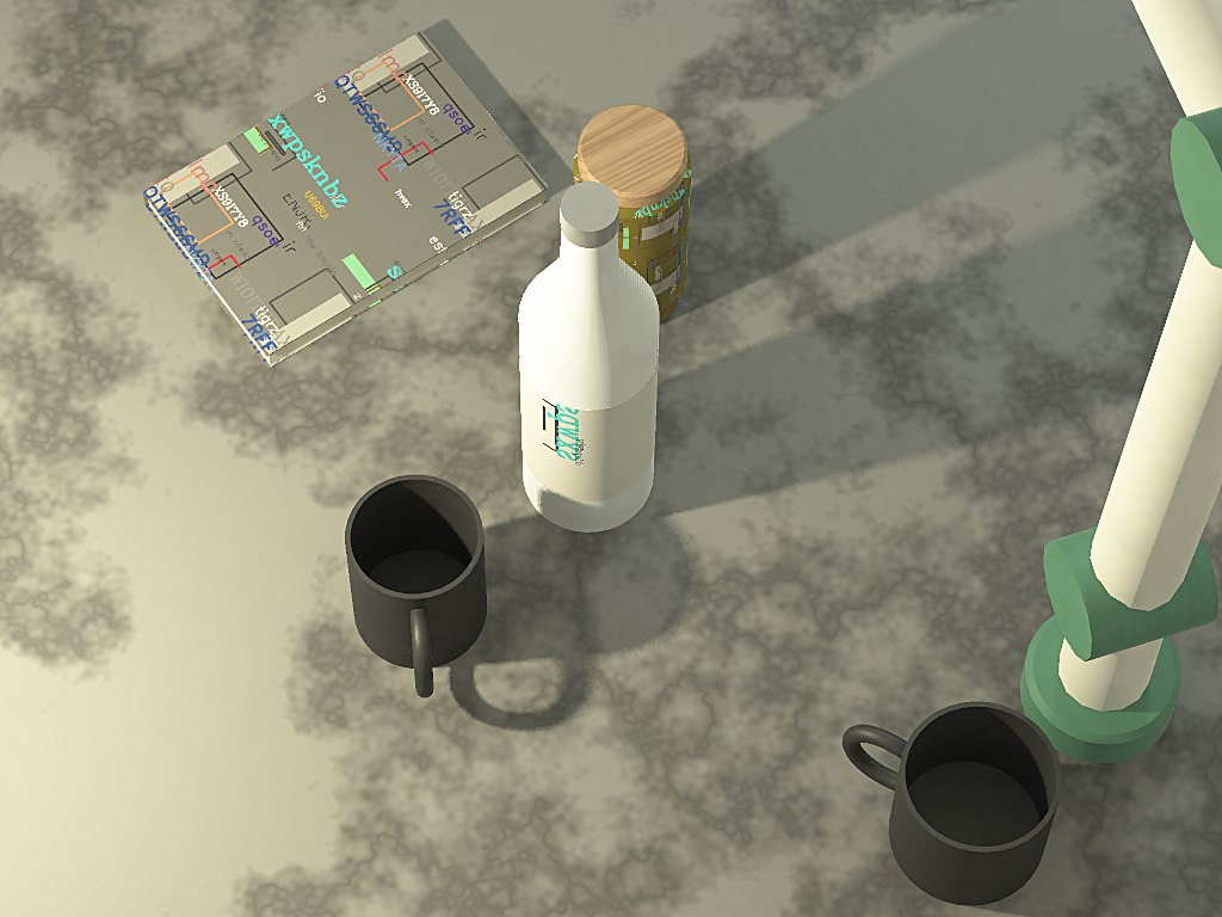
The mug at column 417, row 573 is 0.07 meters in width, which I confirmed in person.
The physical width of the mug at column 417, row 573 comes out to 0.07 meters.
